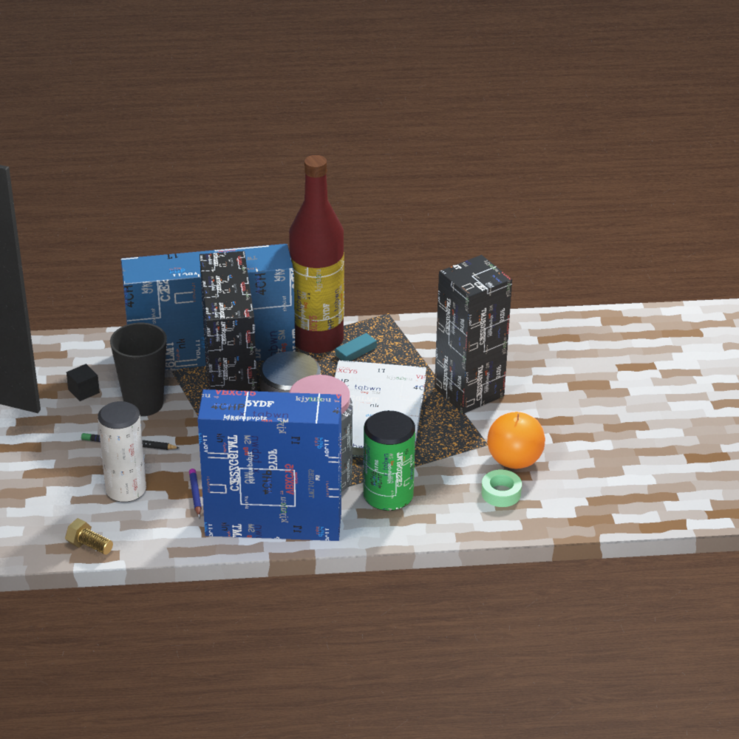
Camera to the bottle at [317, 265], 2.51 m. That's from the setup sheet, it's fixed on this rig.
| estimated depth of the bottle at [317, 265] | 2.51 m |
